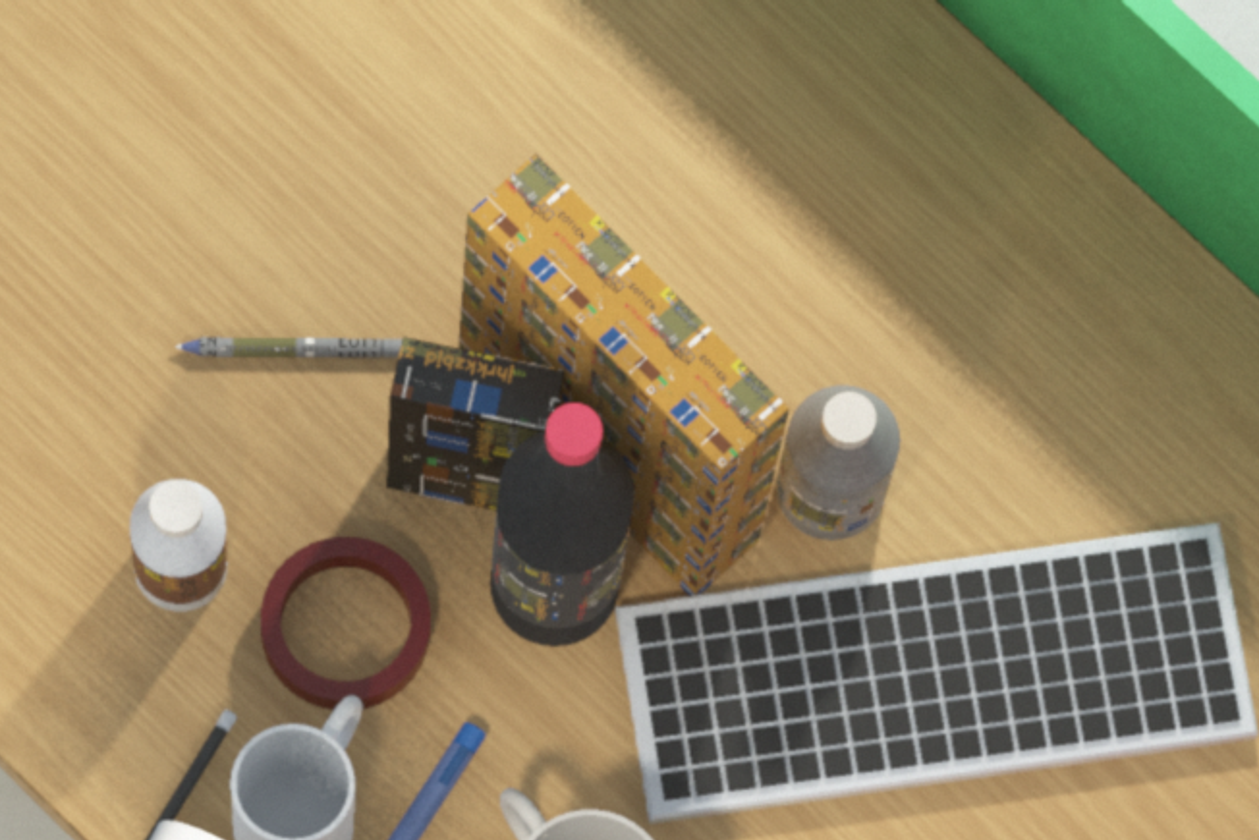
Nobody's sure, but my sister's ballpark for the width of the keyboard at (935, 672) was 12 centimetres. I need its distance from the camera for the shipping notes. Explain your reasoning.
Actual span ≈ 13.1 cm
Endpoints: (921, 563), (952, 781)
Span in pixels = sqrt((952 - 921)^2 + (781 - 563)^2) = 220 px
Focal length ≈ 6350 px
Depth = focal length * actual span / span in pixels = 6350 * 13.1 / 220 = 378.1 cm
